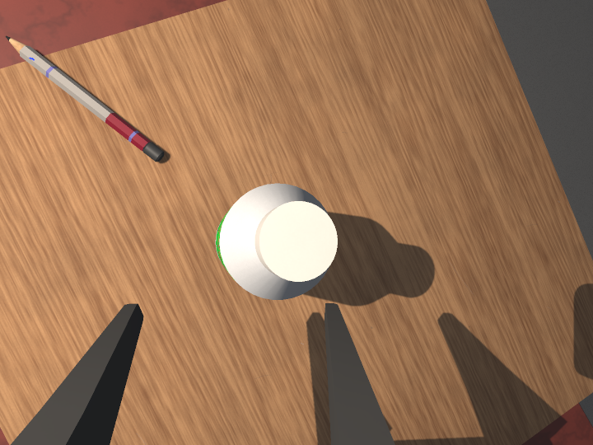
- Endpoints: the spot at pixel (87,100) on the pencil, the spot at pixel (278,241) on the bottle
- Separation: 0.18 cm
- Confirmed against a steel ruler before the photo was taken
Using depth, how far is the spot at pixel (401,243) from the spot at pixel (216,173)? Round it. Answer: 0.15 m.
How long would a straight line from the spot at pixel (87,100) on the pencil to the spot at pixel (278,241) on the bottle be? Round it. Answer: It looks closer to 0.18 m, so I'd double-check that 0.18 cm.
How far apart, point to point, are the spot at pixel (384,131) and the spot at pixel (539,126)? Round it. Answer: 1.28 m.
